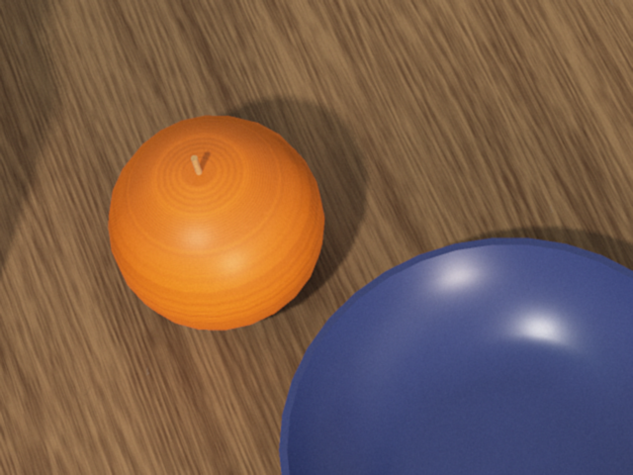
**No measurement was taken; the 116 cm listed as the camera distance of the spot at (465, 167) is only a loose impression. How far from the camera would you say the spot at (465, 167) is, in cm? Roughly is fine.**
92 cm

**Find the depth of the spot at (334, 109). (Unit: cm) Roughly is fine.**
94 cm

